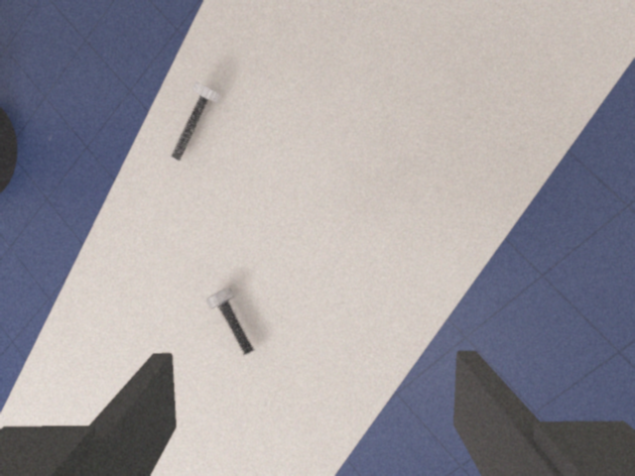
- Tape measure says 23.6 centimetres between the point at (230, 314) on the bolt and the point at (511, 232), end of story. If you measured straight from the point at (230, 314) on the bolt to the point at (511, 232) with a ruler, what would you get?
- 23.6 centimetres
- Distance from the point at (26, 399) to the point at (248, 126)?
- 38 centimetres
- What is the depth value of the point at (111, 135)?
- 42.7 centimetres
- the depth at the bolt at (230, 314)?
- 38.4 centimetres
